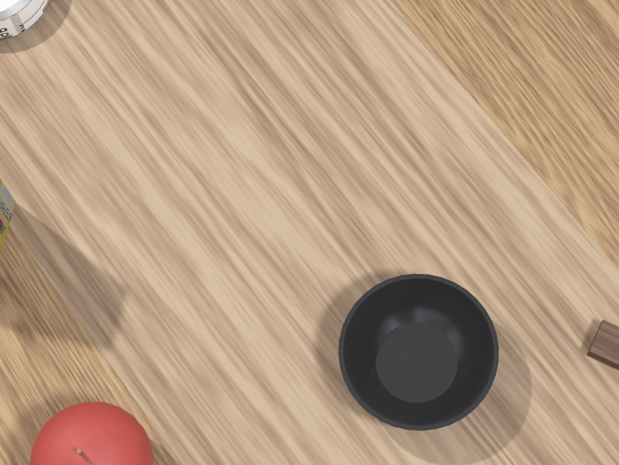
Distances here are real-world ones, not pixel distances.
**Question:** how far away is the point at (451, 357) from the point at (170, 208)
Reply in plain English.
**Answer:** Somewhere around 0.21 m.

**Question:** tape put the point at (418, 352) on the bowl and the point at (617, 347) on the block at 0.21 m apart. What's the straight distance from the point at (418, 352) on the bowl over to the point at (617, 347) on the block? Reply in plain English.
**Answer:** You said it's 0.21 m.

